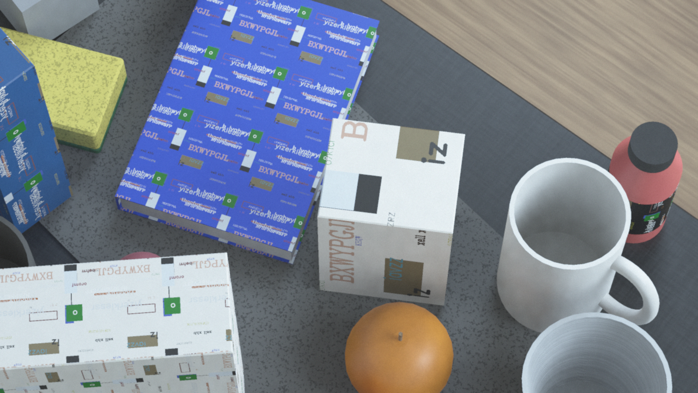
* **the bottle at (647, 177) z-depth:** 1.29m
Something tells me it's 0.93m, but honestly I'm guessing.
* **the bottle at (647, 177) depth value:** 1.29m
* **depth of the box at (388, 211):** 1.24m
